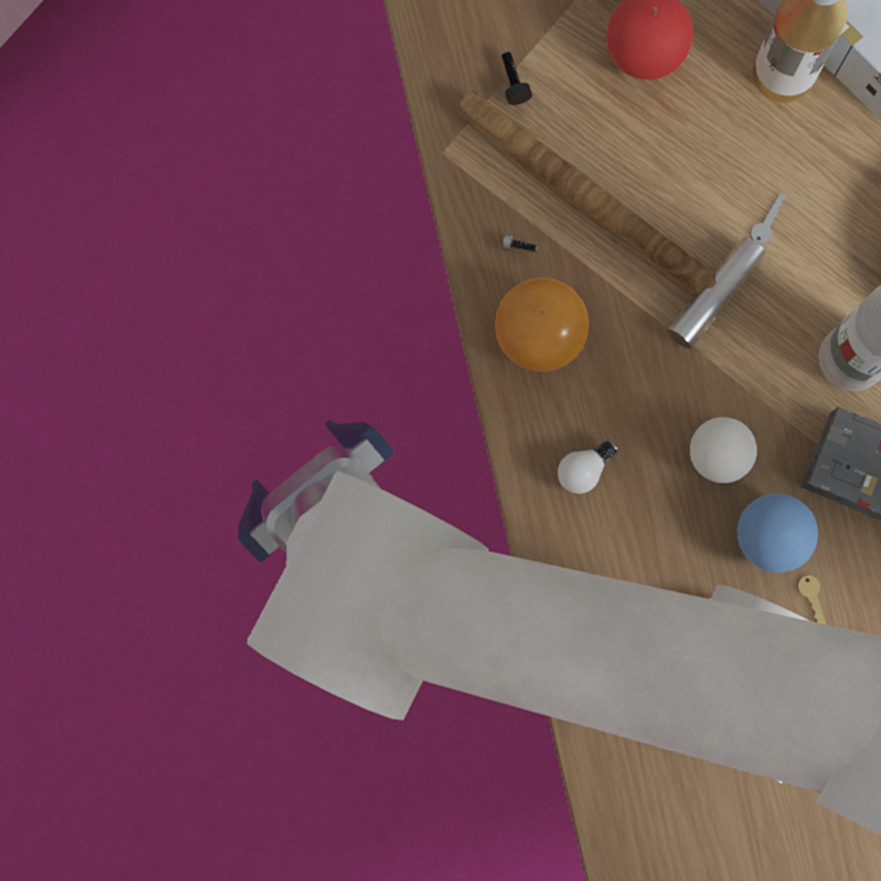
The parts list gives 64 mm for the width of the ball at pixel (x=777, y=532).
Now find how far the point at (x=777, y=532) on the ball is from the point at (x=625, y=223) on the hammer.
305 mm.

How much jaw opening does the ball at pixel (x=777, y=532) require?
64 mm.

